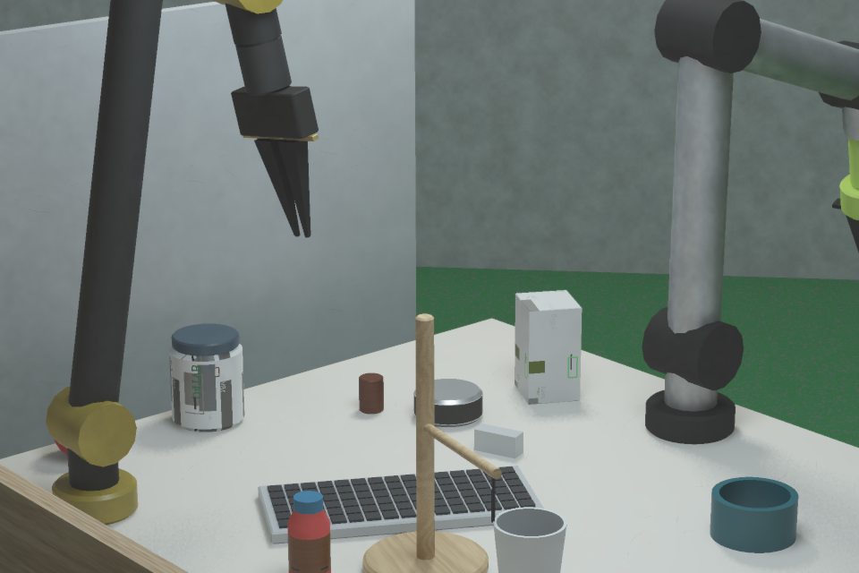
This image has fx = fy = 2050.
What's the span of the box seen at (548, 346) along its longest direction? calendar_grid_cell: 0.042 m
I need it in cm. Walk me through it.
Depth ≈ 258.8 cm
Opposite edges: (548, 291), (548, 402)
Span in the image = 402 − 291 = 111 px
Physical span = depth × span in the image / focal length = 258.8 × 111 / 2050 = 14.0 cm
